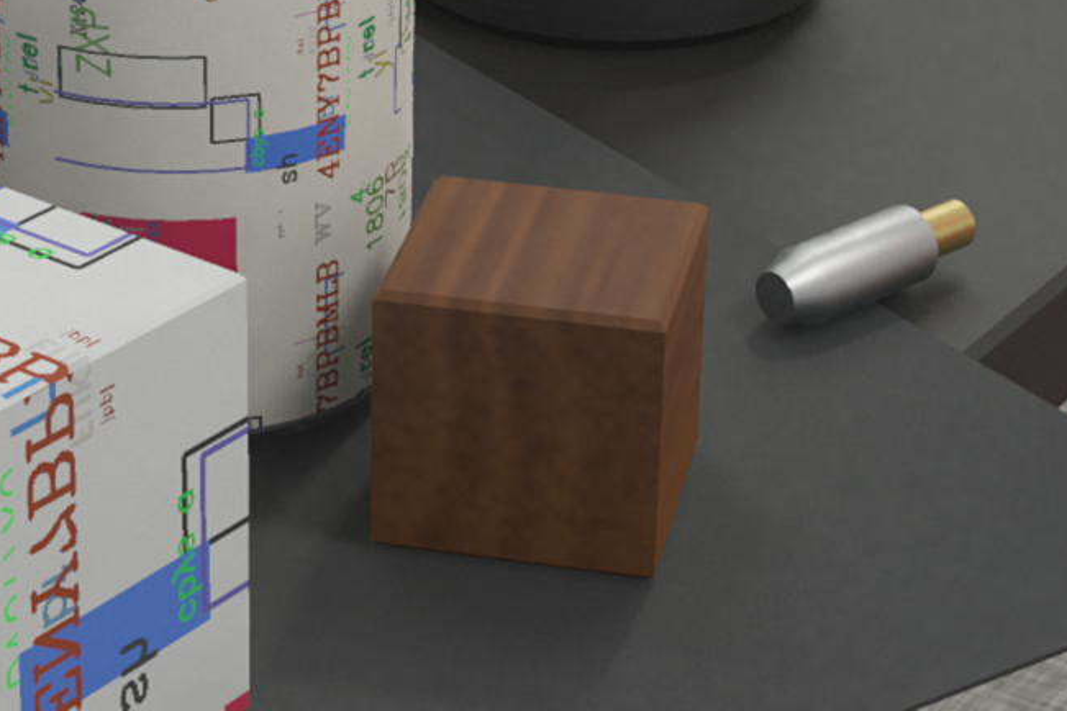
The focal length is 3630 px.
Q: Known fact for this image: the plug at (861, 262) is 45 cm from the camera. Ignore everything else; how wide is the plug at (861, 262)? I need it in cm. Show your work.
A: Distance = 45.0 cm (as stated)
Opposite edges: (850, 222), (880, 297)
Size in the image = sqrt((880 - 850)**2 + (297 - 222)**2) = 81 px
Real size = distance * size in the image / focal length = 45.0 * 81 / 3630 = 1.0 cm
